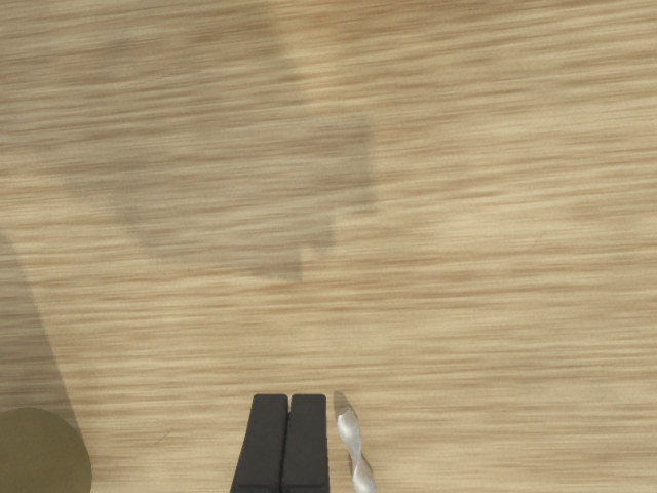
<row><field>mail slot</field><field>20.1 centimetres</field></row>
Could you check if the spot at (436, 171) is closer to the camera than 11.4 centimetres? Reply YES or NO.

NO.

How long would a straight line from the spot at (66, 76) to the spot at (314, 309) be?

~12.4 centimetres.

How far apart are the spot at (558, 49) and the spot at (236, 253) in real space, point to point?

~12.6 centimetres.

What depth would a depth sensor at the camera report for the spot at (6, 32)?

~16.9 centimetres.

